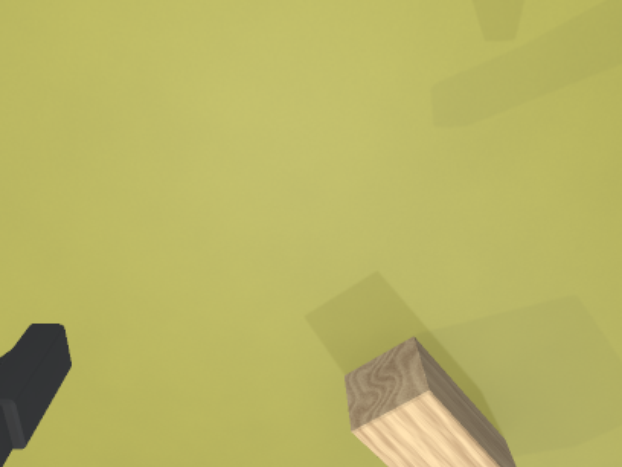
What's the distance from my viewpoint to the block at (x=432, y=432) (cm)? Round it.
16
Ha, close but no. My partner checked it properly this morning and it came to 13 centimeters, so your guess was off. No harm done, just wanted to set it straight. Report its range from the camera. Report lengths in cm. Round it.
13
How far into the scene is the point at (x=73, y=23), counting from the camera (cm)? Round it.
10
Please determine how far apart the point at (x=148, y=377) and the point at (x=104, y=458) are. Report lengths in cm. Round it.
3
